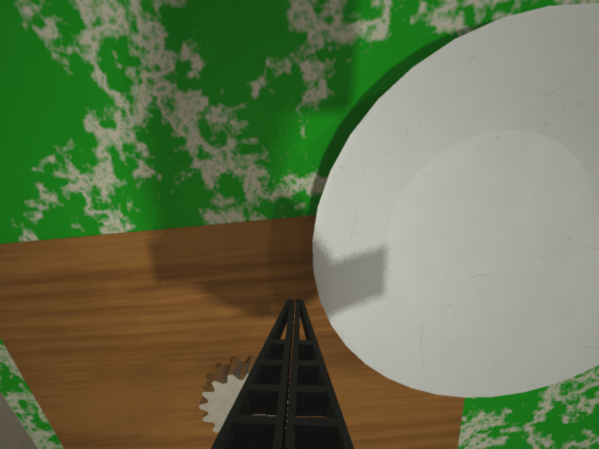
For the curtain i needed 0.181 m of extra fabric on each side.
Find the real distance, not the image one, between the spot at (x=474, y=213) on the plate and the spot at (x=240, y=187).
About 0.107 m apart.

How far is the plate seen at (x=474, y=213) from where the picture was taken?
Maybe 0.117 m.

